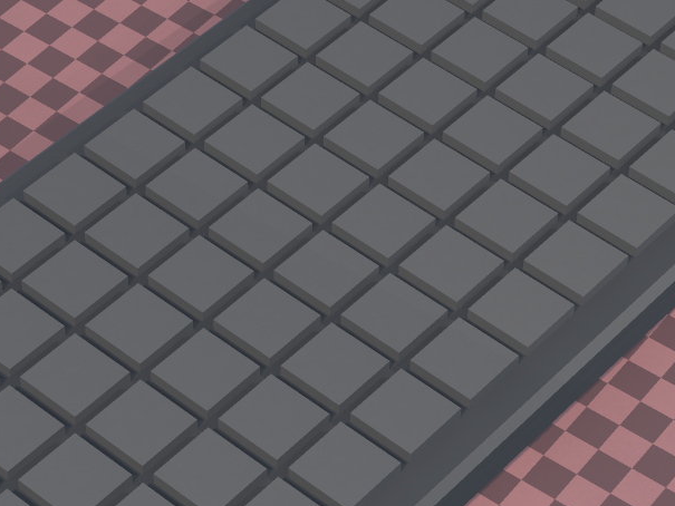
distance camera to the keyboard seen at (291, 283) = 54.4 cm
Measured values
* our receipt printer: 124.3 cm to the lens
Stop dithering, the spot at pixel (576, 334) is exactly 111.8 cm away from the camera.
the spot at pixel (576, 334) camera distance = 111.8 cm
